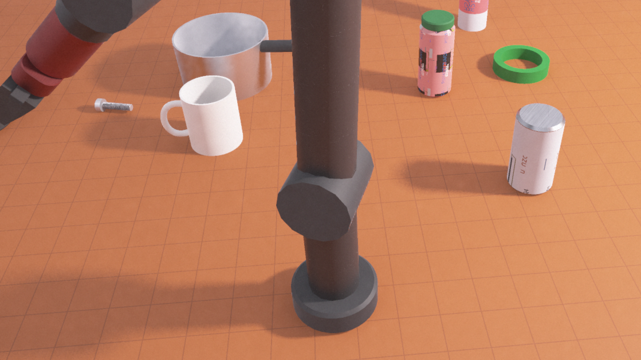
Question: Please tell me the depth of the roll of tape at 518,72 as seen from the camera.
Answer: ~1141 millimetres

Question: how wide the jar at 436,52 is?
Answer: ~57 millimetres

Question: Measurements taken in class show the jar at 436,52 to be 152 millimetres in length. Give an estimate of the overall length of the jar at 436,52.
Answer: 152 millimetres

